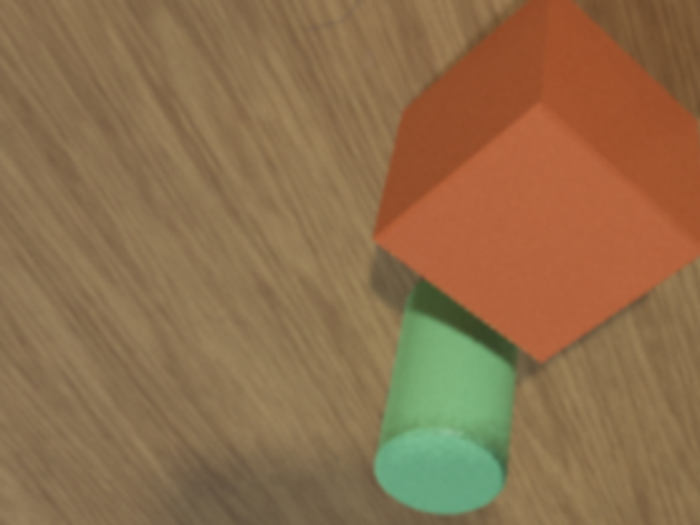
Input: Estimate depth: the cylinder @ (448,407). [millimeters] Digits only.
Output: 300
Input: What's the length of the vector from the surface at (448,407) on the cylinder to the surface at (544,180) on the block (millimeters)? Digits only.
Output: 74
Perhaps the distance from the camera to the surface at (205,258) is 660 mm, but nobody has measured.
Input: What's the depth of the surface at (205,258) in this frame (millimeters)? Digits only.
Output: 353
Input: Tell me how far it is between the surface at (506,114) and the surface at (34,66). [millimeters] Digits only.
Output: 128
